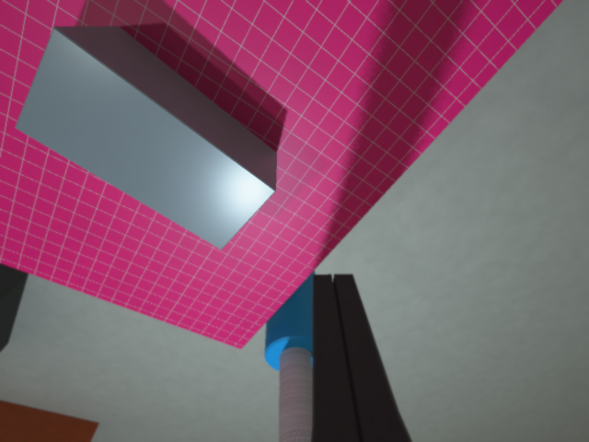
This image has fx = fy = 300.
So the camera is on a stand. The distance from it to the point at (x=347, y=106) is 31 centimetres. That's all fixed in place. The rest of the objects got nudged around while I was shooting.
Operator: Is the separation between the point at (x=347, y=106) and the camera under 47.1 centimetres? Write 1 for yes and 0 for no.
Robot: 1
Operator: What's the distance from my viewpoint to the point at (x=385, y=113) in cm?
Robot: Around 31.5 centimetres
